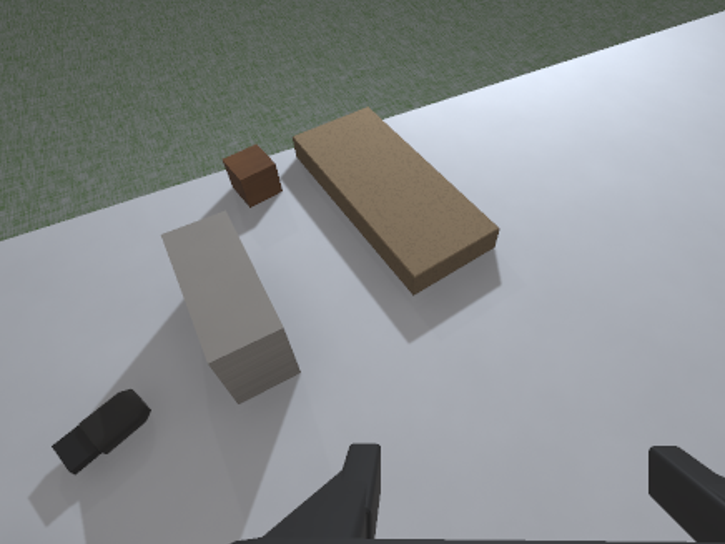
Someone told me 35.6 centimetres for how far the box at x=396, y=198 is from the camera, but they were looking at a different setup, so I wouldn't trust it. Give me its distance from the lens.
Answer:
Roughly 37.3 centimetres.
